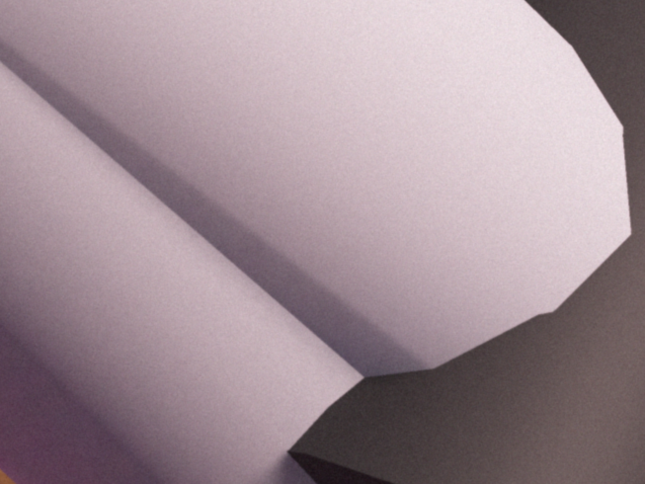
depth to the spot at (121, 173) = 26.5 cm
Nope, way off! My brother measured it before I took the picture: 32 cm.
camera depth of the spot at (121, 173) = 32 cm
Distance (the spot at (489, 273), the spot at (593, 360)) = 2.4 cm
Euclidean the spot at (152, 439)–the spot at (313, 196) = 5 cm
